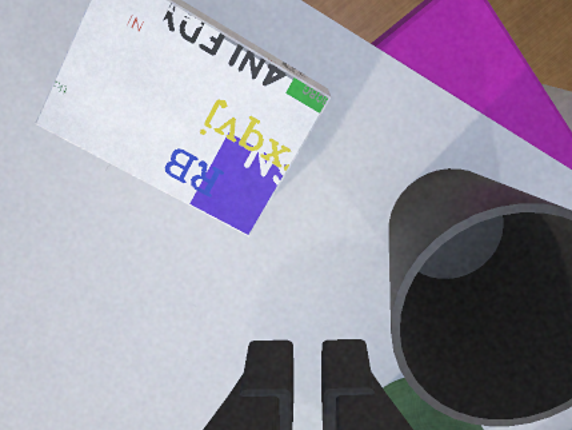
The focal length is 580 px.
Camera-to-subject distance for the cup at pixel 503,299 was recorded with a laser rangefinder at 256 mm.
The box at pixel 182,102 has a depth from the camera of 234 mm.
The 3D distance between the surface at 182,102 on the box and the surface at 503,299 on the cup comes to 165 mm.
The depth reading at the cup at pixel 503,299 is 256 mm.
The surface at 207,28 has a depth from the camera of 225 mm.
